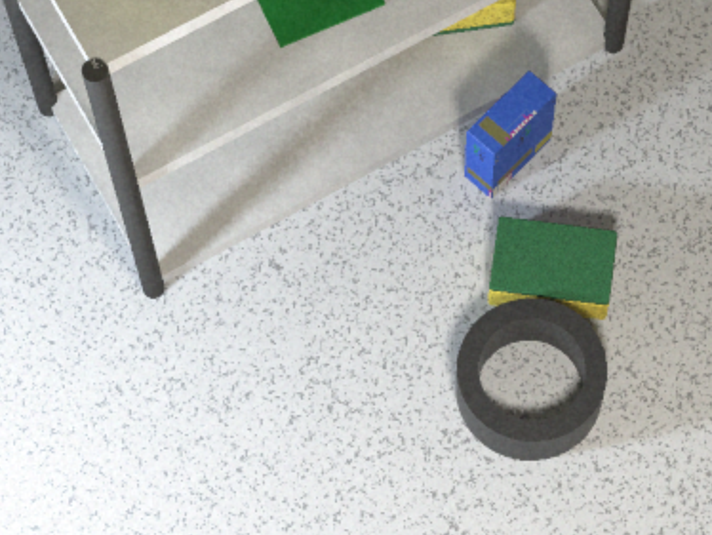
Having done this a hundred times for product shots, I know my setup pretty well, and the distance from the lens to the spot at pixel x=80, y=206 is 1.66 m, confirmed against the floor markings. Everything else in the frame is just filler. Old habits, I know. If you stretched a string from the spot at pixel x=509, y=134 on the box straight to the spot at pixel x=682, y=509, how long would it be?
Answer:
0.25 m
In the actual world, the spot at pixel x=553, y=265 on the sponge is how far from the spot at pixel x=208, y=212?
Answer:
0.22 m
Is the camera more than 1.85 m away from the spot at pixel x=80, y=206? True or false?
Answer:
false
